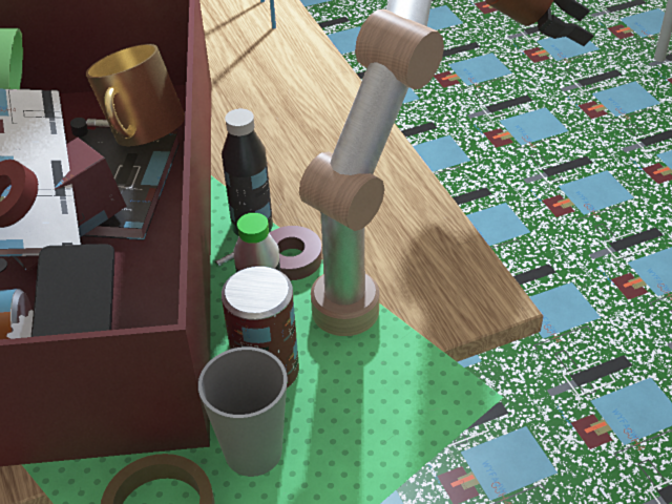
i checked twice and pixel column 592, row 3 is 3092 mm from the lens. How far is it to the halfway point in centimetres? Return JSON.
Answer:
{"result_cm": 154.6}
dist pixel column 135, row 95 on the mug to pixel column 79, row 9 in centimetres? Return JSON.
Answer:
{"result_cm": 21.3}
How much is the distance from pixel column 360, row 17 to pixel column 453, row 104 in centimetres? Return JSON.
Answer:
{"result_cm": 53.6}
